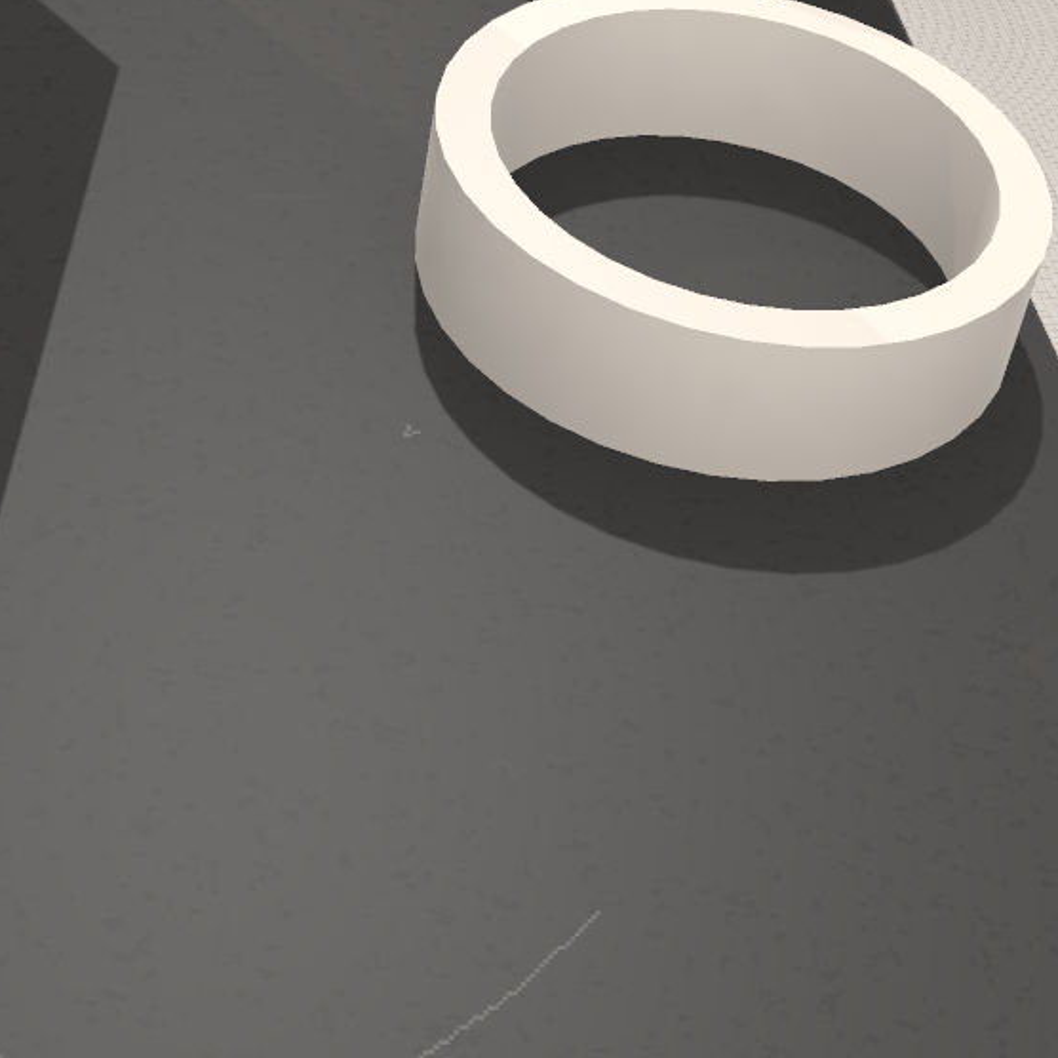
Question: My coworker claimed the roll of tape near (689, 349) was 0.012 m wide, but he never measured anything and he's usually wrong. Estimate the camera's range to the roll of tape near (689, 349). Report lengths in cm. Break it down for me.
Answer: Real size ~ 8.7 cm
Opposite edges: (431, 133), (1018, 328)
Size in the image = sqrt((1018 - 431)**2 + (328 - 133)**2) = 619 px
Focal length ~ 2590 px
Depth = focal length * real size / size in the image = 2590 * 8.7 / 619 = 36.4 cm
